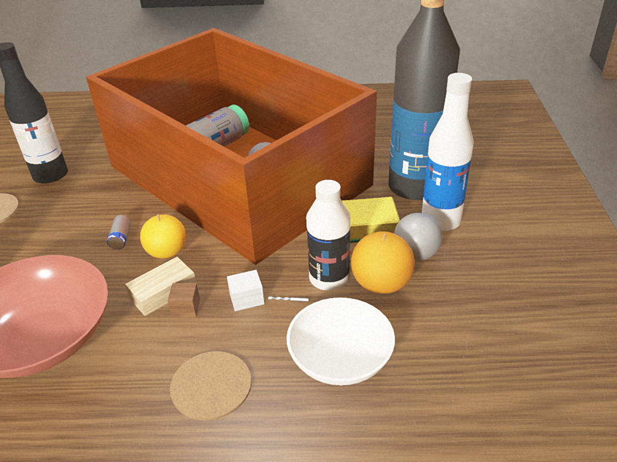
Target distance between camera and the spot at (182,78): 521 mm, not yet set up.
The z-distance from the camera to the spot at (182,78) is 1094 mm.
